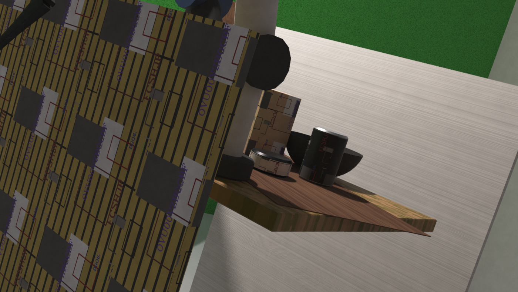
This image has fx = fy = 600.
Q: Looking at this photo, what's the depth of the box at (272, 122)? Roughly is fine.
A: Roughly 52 in
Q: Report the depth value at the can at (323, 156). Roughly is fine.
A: Roughly 47 in
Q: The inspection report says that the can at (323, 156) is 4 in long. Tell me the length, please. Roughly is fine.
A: 4 in
